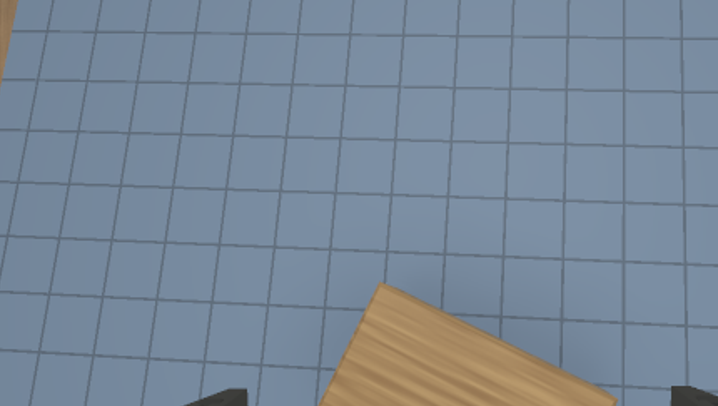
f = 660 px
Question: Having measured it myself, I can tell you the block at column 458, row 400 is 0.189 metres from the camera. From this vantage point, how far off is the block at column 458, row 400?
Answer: 0.189 metres.

